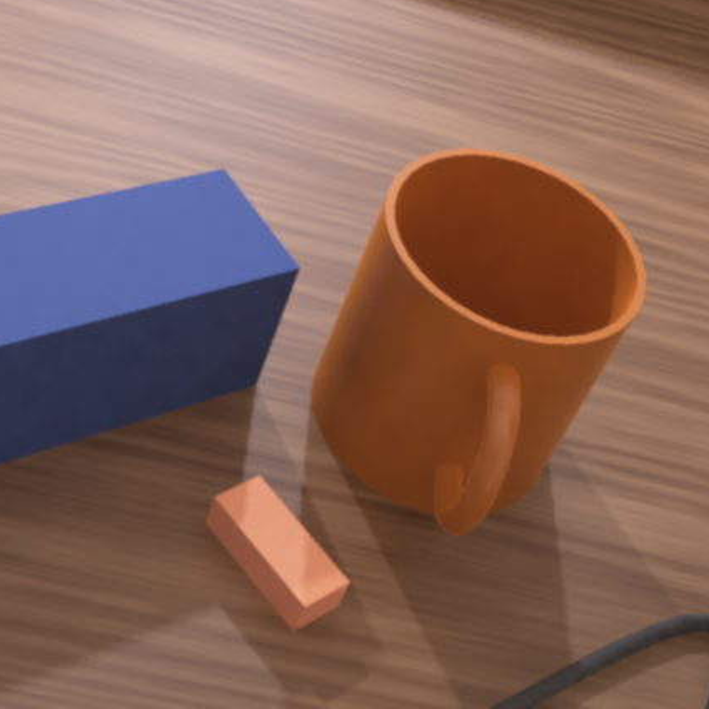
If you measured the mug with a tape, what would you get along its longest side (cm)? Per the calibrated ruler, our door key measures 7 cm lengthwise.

12.7 cm

